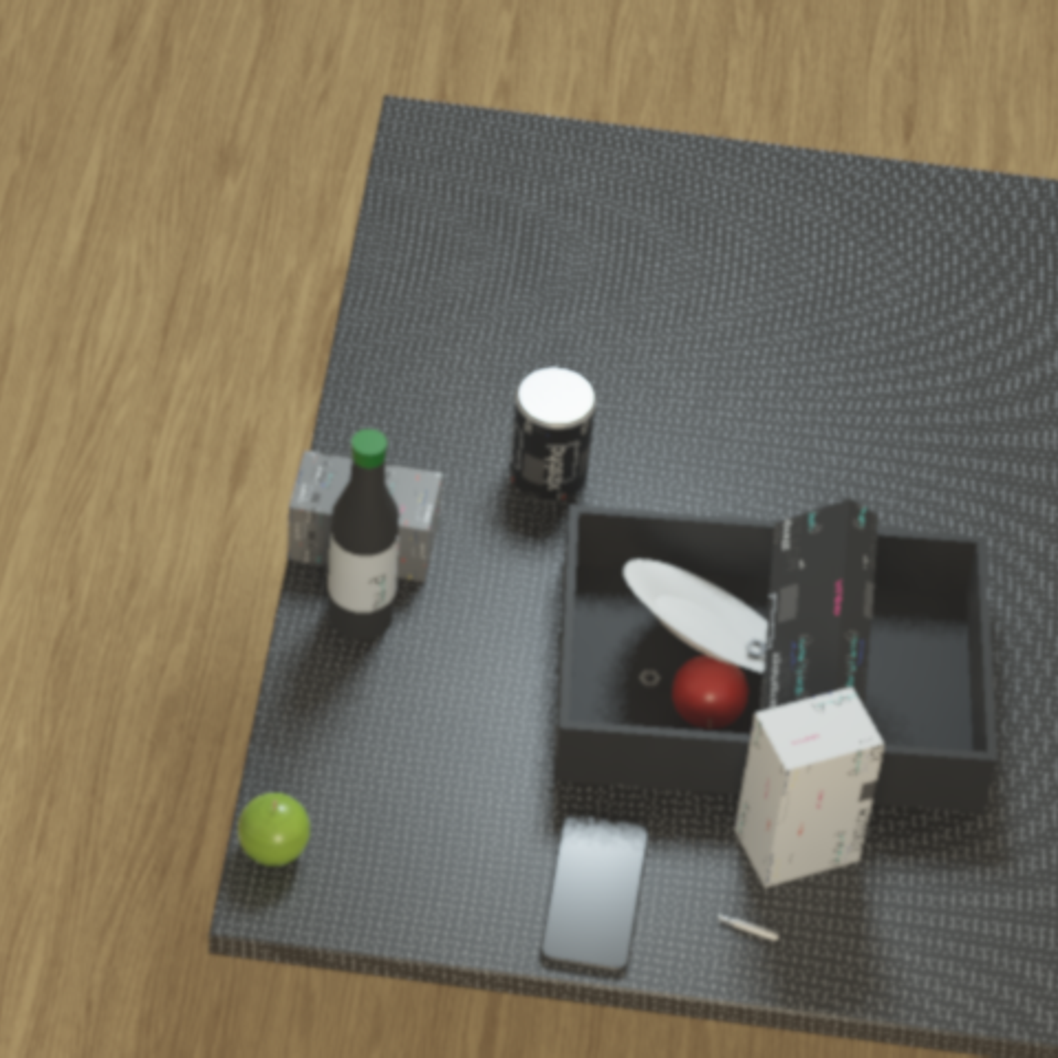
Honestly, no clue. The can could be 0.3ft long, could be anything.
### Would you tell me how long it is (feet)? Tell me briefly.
The longest visible dimension of the can is 0.4ft.

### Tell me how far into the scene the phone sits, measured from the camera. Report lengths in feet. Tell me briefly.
The distance between the lens and the phone is 10.7ft.

